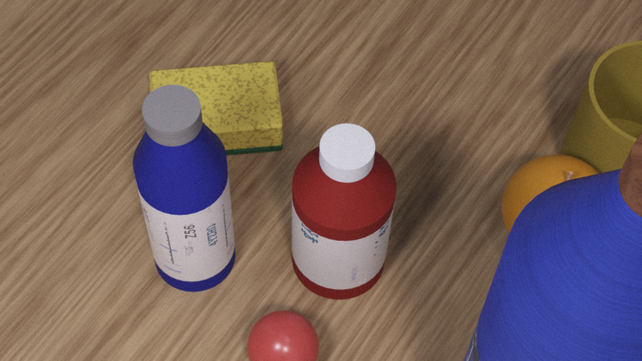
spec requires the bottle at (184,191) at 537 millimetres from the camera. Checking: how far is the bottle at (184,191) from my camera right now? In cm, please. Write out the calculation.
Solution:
Actual span ≈ 5.0 cm
Edge pixels: (140, 197), (228, 178)
Apparent span = √((228 − 140)² + (197 − 178)²) = 90 px
Focal length ≈ 1080 px
Depth = focal length × actual span / apparent span = 1080 × 5.0 / 90 = 60.0 cm
